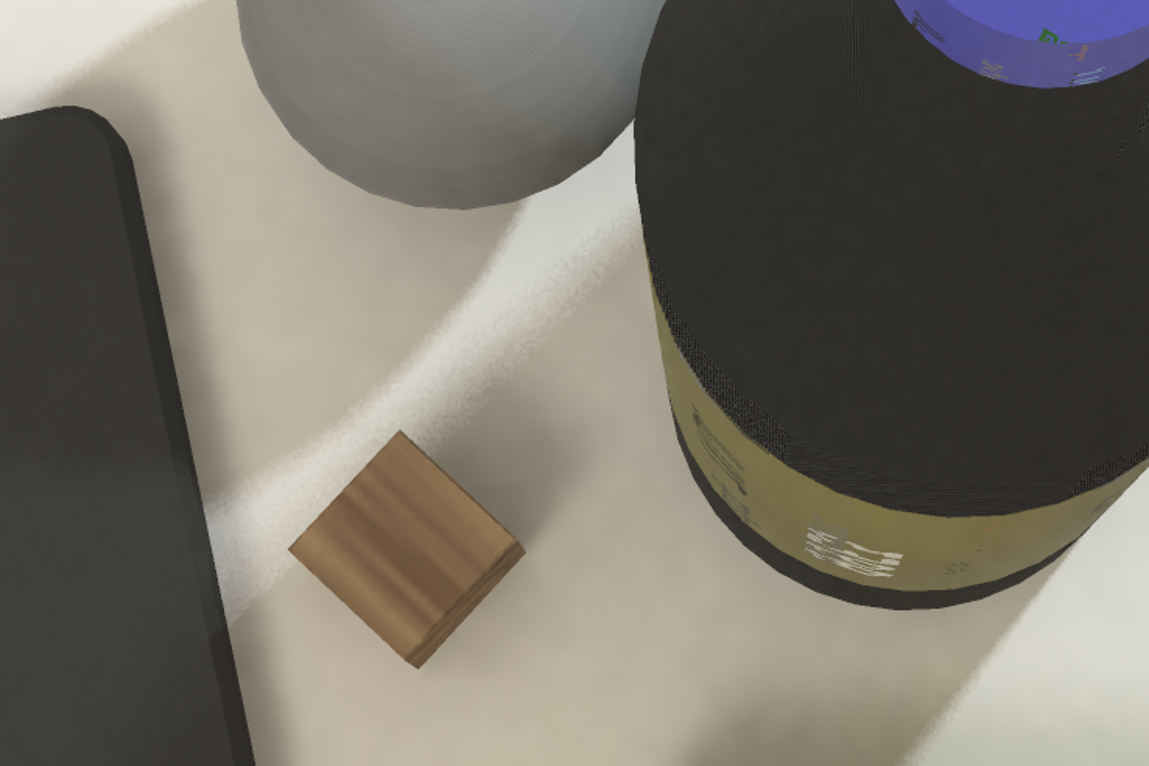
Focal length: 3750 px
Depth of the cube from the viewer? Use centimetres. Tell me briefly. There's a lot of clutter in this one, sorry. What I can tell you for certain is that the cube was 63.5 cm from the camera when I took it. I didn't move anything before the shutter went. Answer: 63.5 cm from the camera.
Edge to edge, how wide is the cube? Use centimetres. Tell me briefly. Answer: 3.1 cm
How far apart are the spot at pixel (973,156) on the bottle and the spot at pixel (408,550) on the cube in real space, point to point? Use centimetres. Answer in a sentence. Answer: I get 27 cm.
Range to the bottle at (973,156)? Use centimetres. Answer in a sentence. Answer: It's 39 cm away.
